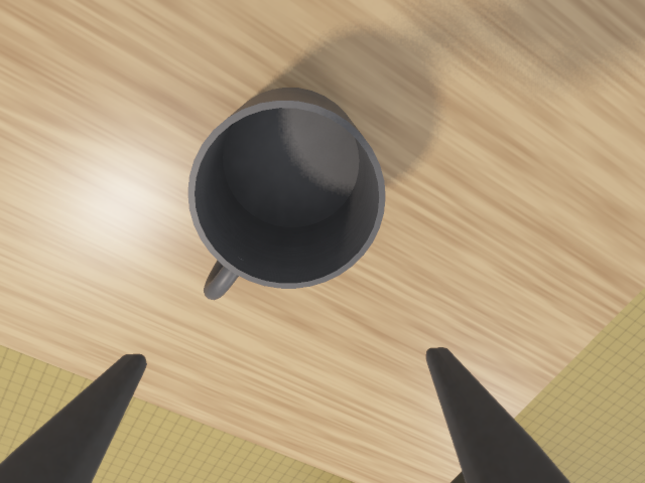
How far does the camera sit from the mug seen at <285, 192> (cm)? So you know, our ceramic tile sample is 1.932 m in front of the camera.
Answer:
Approx. 27.4cm.
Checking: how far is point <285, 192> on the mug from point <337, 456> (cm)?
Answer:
Approx. 24.3cm.
